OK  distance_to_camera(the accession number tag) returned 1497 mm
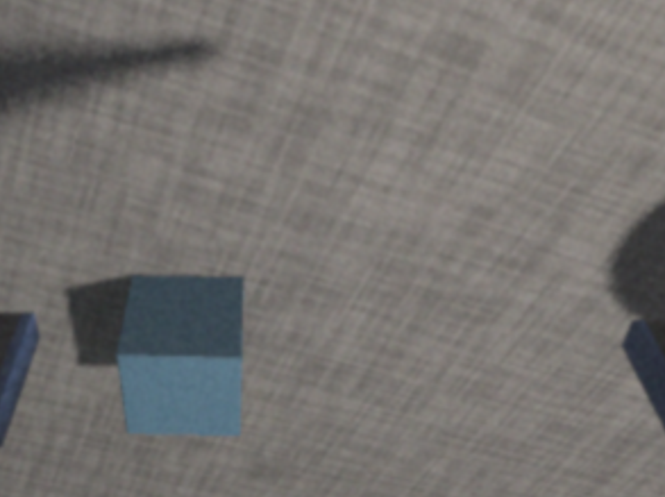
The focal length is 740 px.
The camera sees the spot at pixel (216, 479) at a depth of 355 mm.
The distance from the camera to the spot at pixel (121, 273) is 269 mm.
